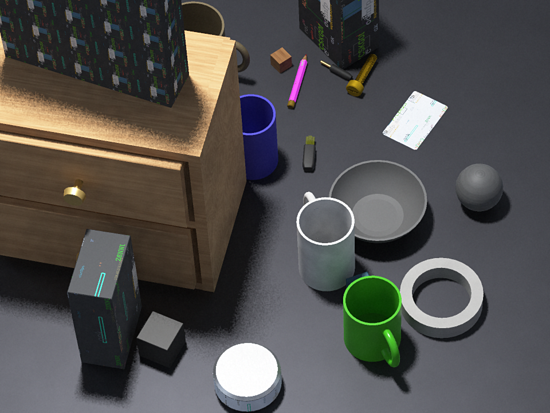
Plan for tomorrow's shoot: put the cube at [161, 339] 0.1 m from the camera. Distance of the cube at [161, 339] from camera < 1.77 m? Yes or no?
no

